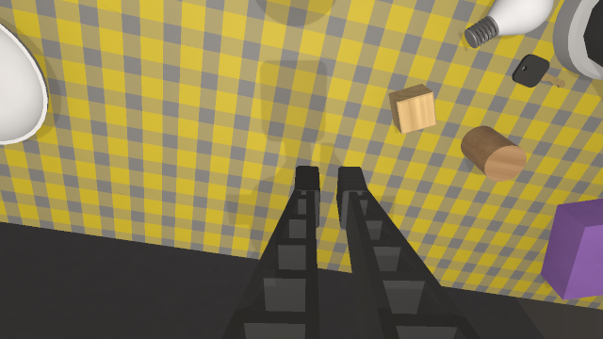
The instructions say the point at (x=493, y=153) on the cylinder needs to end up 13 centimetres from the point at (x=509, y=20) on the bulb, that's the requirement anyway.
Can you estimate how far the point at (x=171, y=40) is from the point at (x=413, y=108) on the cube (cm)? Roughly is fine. 20 centimetres
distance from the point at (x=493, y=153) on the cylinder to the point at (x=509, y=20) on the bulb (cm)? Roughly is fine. 10 centimetres
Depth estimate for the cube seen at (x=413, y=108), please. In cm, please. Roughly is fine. 26 centimetres
